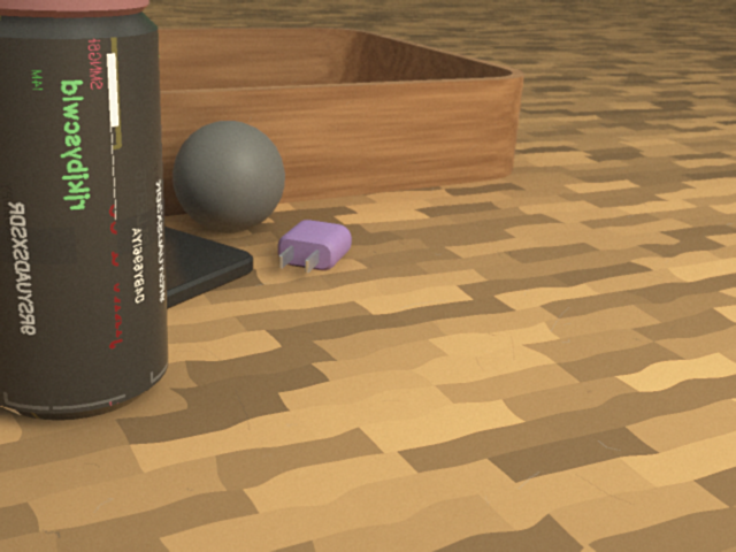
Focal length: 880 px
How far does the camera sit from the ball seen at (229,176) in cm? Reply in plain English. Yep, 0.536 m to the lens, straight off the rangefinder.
It's 53.6 cm away.
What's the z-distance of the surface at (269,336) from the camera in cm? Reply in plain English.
The depth is 43.9 cm.
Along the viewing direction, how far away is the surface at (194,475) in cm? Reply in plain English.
32.7 cm.
